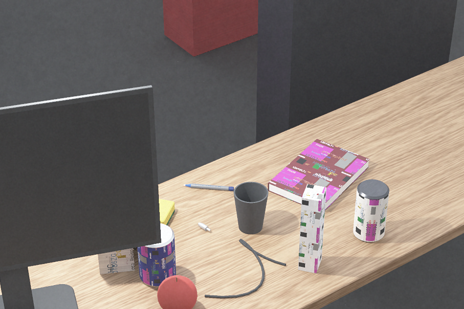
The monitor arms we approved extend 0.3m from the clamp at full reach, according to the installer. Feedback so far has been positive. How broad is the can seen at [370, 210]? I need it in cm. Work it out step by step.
Depth ≈ 221.6 cm
Endpoints: (355, 209), (386, 212)
Size in pixels = √((386 − 355)² + (212 − 209)²) = 31 px
Focal length ≈ 1080 px
True size = depth × size in pixels ÷ focal length = 221.6 × 31 ÷ 1080 = 6.4 cm
